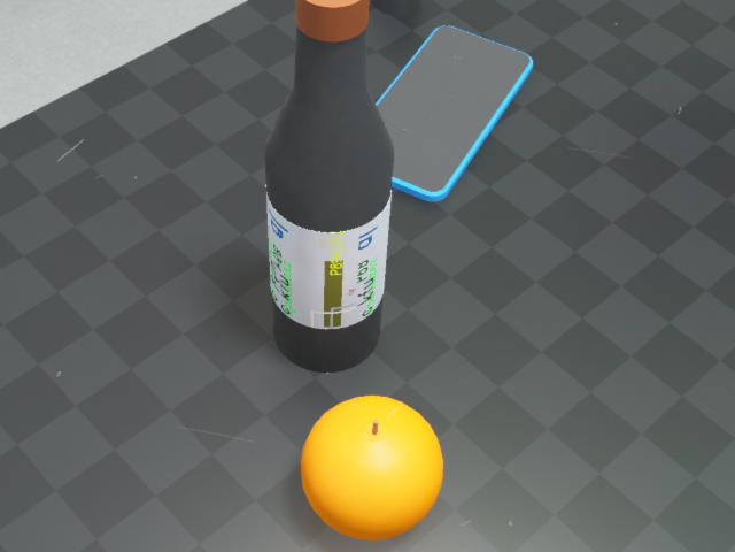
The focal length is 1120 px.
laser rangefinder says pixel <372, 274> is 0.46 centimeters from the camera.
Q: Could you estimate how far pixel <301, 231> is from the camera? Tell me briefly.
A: It's 52.2 centimeters away.
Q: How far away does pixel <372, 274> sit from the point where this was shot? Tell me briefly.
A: Roughly 55.8 centimeters. The 0.46 centimeters figure must have the wrong number or unit.
